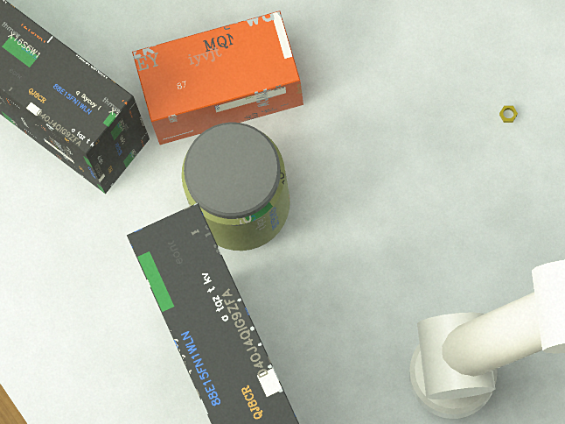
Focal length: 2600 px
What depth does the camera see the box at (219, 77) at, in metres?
Approximately 2.05 m.
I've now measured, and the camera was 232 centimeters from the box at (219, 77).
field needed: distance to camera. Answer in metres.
2.32 m.
